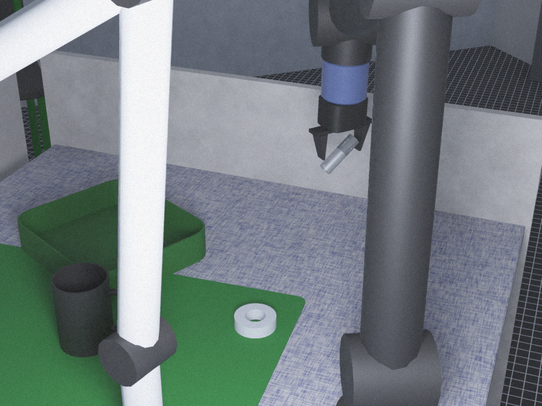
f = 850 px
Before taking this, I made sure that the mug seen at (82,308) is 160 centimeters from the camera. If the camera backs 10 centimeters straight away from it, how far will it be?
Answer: That comes to 170 centimeters.
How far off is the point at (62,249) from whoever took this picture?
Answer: The camera is 200 centimeters from the point at (62,249).
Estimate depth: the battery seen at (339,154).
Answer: Depth: 178.6 centimeters.
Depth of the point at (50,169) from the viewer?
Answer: The depth is 239.3 centimeters.
